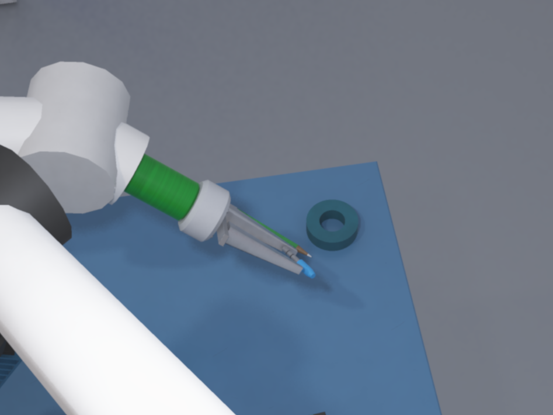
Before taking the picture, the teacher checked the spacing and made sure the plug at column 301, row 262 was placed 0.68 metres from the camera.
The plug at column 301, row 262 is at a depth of 0.68 metres.
